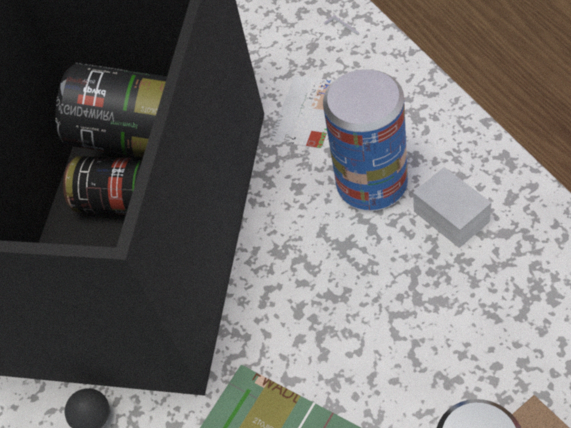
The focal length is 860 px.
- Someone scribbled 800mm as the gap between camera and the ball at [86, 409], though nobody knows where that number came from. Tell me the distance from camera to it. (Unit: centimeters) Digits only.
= 67.1
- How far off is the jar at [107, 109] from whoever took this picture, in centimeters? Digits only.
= 72.9
